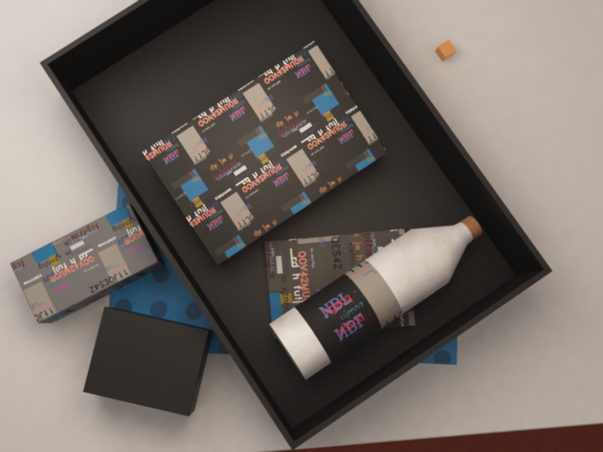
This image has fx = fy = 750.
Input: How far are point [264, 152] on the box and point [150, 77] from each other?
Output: 8.8 inches
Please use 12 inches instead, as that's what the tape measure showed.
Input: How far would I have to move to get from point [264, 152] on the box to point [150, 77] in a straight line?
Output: 12 inches
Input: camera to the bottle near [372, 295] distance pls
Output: 52.3 inches
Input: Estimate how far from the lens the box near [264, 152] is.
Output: 55.3 inches
